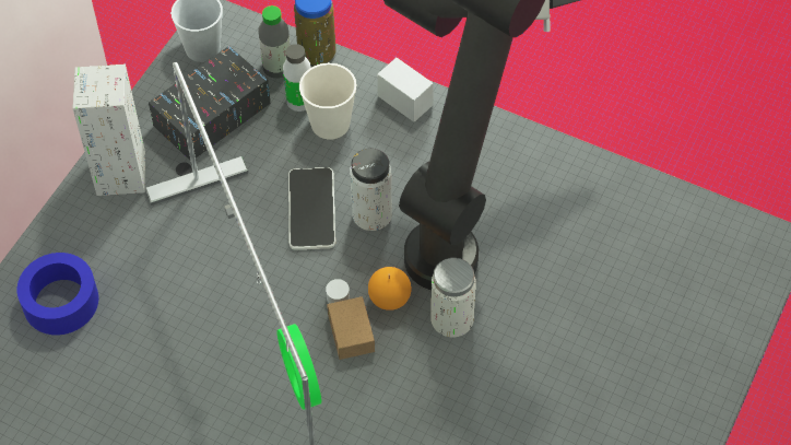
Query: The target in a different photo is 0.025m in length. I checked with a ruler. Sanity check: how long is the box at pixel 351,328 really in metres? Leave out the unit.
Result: 0.08
